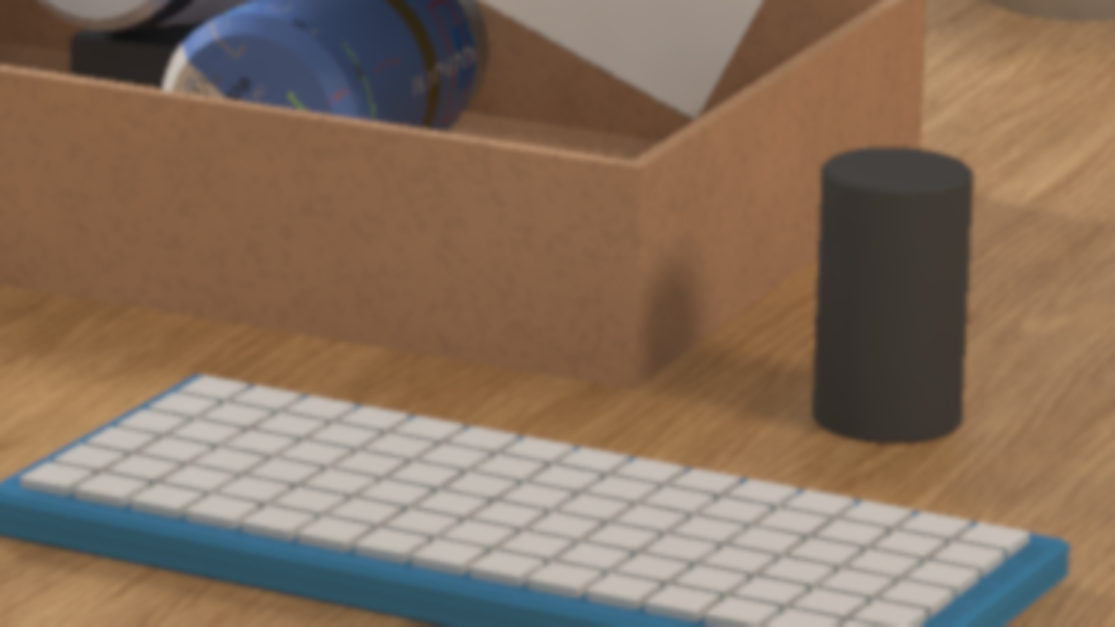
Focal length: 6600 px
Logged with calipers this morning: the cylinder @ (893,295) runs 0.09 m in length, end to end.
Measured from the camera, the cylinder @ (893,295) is 2.02 m away.
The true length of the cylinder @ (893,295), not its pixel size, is 0.09 m.
